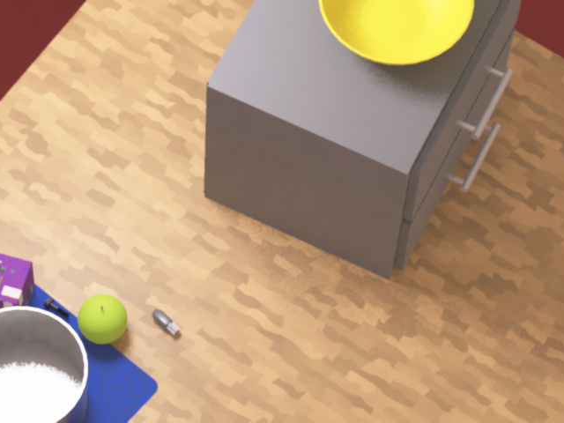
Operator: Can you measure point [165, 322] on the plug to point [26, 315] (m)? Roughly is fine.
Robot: 0.2
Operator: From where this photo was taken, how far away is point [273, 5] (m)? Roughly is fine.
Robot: 3.2
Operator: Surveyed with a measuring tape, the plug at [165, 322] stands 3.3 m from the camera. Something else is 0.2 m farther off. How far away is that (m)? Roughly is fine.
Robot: 3.5
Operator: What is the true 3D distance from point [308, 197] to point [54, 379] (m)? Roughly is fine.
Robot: 0.4
